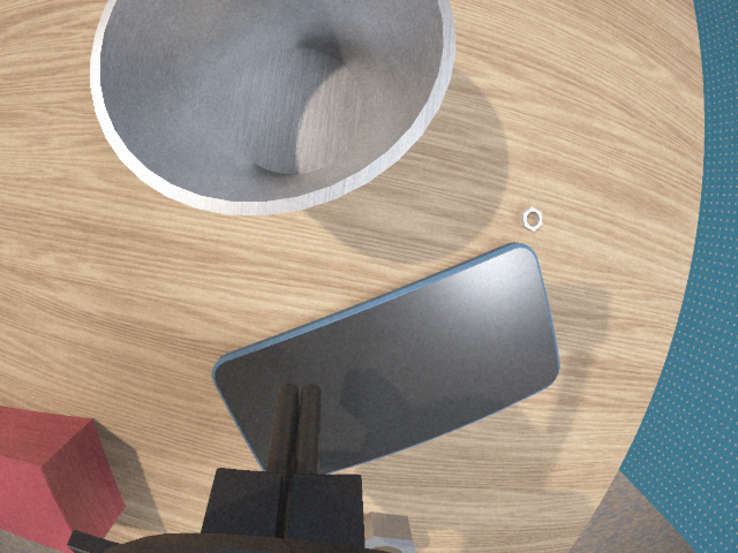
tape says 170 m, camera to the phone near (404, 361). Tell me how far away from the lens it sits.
It looks closer to 168 millimetres, so I'd double-check that 170 m.
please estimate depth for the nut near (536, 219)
169 millimetres
